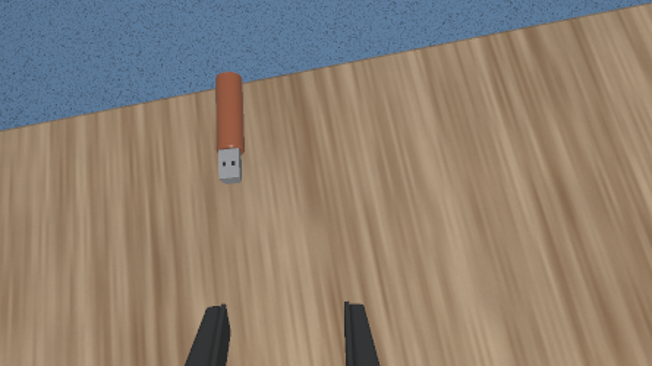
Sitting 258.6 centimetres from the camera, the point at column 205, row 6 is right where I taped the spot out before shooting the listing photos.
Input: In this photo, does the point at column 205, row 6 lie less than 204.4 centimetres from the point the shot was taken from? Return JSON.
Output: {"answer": false}
